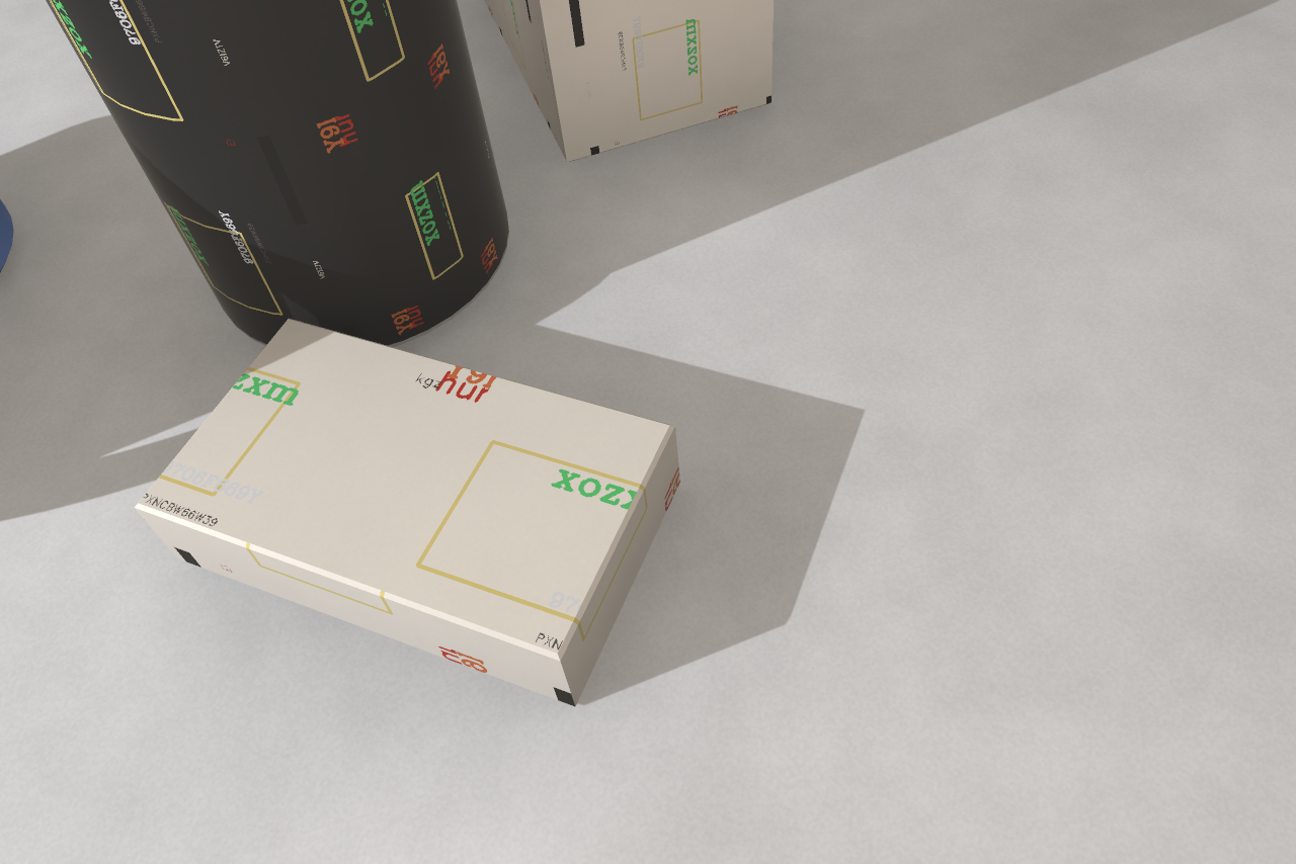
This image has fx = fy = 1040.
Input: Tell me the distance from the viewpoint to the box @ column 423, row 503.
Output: 7.6 in
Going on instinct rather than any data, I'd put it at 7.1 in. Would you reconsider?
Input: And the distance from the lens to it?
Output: 7.6 in
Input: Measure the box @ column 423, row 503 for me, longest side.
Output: 3.6 in
